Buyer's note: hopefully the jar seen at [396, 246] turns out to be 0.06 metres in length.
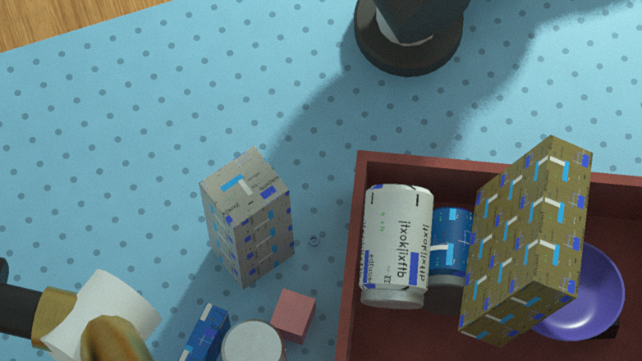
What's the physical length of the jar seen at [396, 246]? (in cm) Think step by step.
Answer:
Depth ~ 265.8 cm
Endpoints: (391, 307), (400, 184)
Apparent size = sqrt((400 - 391)**2 + (307 - 184)**2) = 123 px
Focal length ~ 2310 px
True size = depth * apparent size / focal length = 265.8 * 123 / 2310 = 14.2 cm
